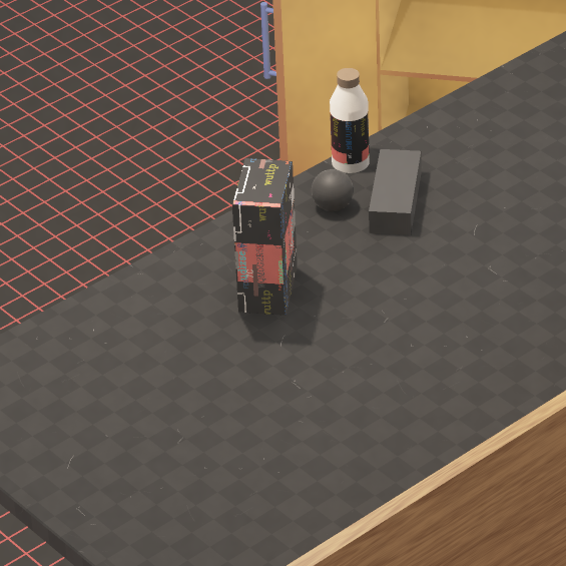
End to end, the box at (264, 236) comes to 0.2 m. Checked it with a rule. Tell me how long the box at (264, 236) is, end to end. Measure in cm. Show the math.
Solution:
Actual size = 20.0 cm (your figure)
Answer: 20.0 cm
